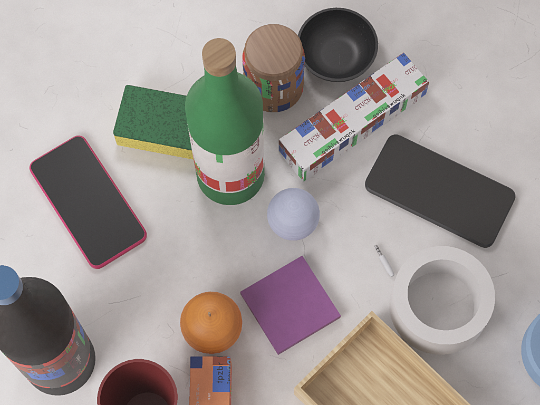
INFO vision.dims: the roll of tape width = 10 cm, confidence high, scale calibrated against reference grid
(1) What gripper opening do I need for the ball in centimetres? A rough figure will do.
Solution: 5
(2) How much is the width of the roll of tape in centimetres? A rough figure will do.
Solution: 10
